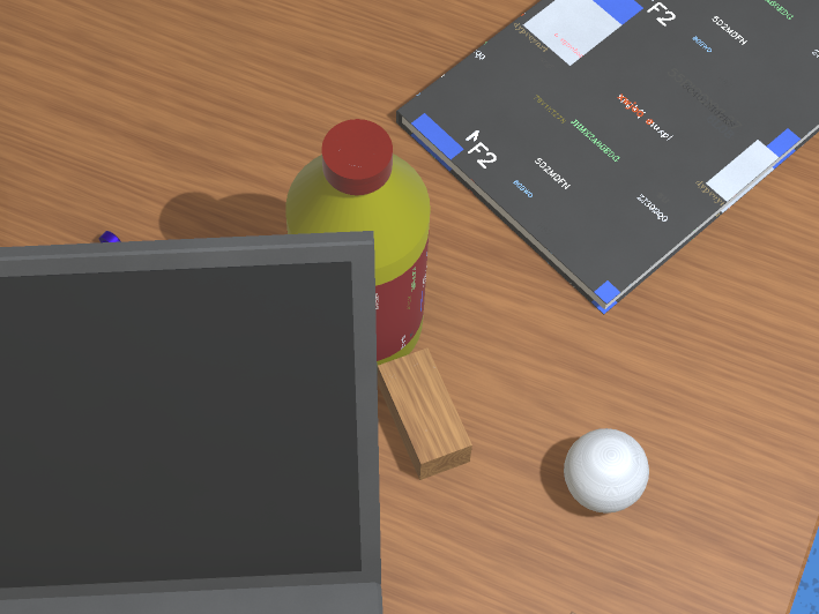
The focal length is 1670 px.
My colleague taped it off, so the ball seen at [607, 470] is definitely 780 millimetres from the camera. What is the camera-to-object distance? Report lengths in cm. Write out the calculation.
Distance from the camera = 78.0 cm (your figure)
So the depth is 78.0 cm.
